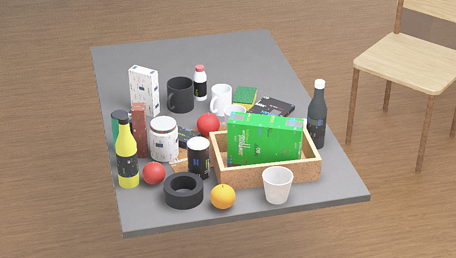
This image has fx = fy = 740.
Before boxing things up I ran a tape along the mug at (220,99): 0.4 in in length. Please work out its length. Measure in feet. I think there's been a mix-up: it looks like 0.4 feet, not 0.4 in.
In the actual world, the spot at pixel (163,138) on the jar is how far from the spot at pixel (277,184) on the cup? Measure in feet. 1.2 feet
